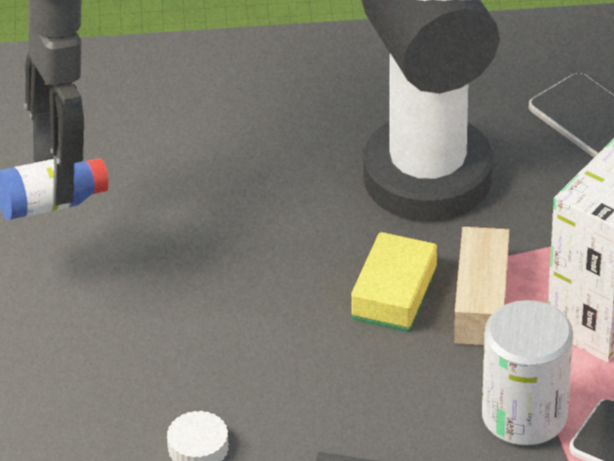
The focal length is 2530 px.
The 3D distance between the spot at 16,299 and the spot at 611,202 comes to 0.56 metres.
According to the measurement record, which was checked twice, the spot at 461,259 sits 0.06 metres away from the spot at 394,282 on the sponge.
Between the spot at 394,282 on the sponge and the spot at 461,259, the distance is 0.06 metres.
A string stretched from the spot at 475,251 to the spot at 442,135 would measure 0.11 metres.
